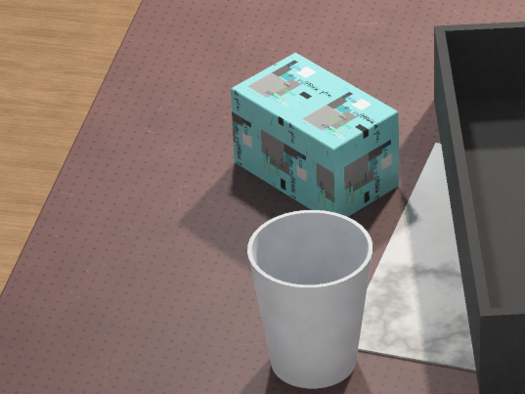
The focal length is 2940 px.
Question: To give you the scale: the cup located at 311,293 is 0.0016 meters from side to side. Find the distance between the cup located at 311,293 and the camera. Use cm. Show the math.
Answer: 0.0016 meters can't be right, so I'll go by the picture.
Real span ≈ 7.9 cm
Edge pixels: (257, 299), (365, 299)
Apparent span = 365 - 257 = 108 px
Depth = focal length * real span / apparent span = 2940 * 7.9 / 108 = 215.1 cm
